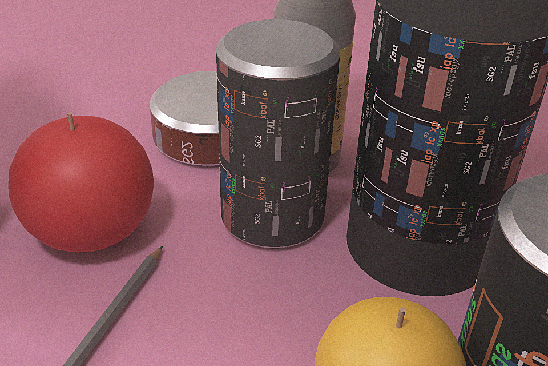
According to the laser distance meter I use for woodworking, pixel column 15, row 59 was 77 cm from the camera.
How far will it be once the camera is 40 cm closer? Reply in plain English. That would be 37 cm.
